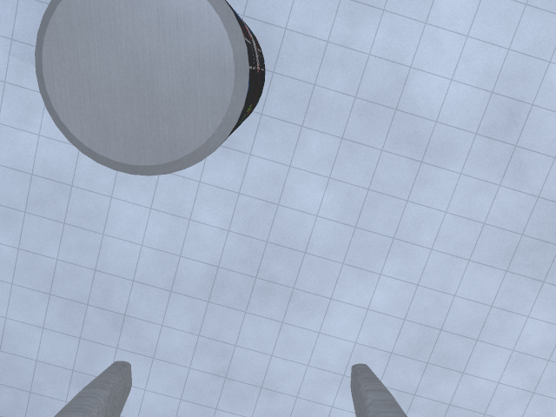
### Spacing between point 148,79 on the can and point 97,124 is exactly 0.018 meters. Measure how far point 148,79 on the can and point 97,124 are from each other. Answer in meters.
0.018

